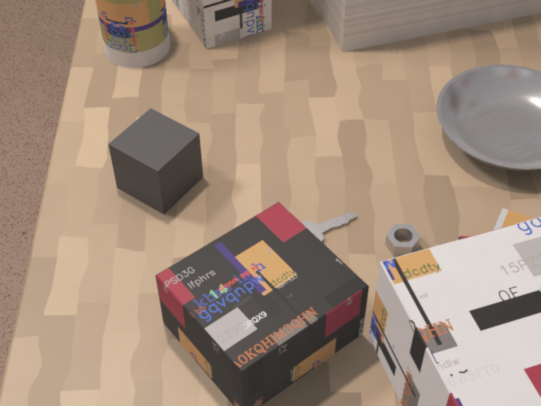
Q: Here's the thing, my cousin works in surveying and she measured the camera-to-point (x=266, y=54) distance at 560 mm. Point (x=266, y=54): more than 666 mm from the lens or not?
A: no
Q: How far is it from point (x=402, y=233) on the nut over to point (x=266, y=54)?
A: 166 mm
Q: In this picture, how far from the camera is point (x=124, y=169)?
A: 466 mm
